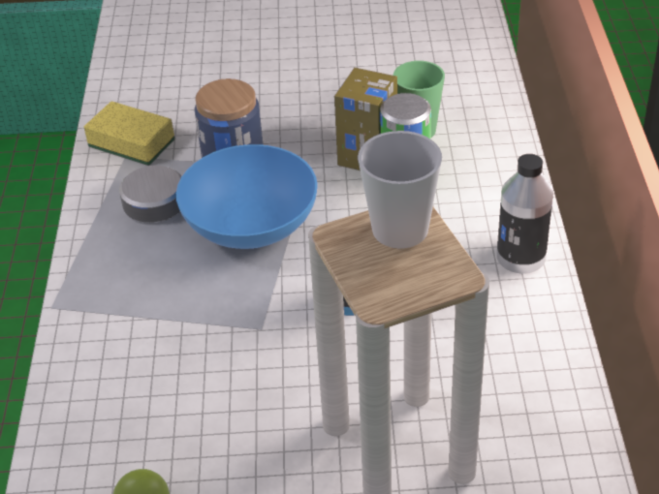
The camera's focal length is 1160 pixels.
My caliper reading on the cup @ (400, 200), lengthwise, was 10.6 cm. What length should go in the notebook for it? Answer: It's 10.6 cm long.
